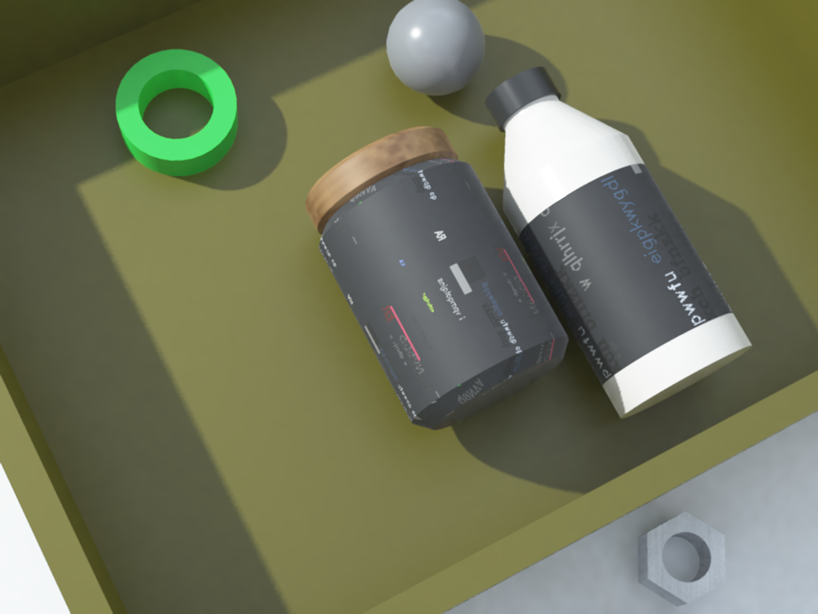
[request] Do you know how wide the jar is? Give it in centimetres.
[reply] 6.9
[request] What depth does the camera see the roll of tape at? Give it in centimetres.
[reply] 62.5
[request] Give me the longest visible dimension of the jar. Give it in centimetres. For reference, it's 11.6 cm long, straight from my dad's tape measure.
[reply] 11.6
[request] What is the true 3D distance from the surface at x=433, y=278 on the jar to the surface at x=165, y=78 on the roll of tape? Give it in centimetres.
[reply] 16.2
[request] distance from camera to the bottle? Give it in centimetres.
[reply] 57
